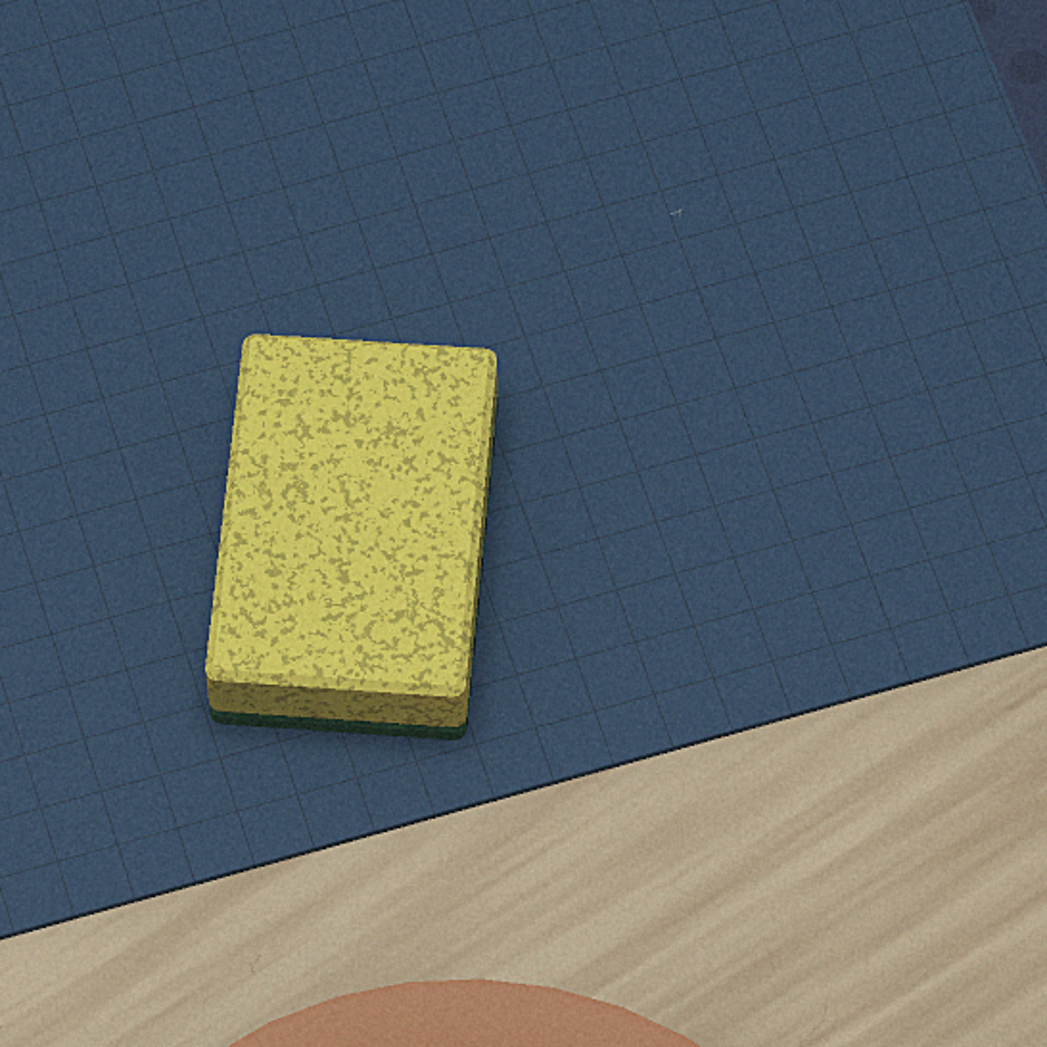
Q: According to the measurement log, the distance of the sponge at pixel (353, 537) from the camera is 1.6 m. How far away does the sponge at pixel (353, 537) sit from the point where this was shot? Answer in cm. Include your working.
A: Depth ≈ 160.0 cm (as stated)
No estimate is needed, so the answer is 160.0 cm.
